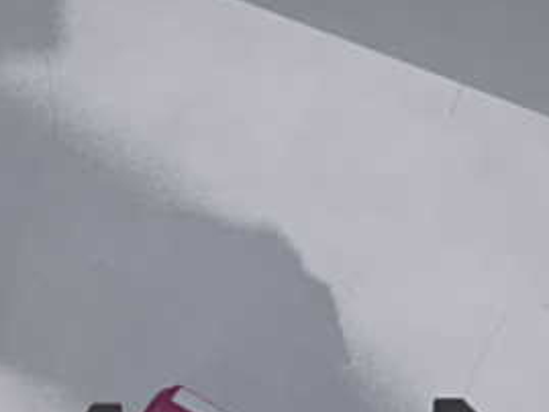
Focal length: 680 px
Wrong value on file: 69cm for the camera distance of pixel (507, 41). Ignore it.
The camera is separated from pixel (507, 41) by 129.7cm.
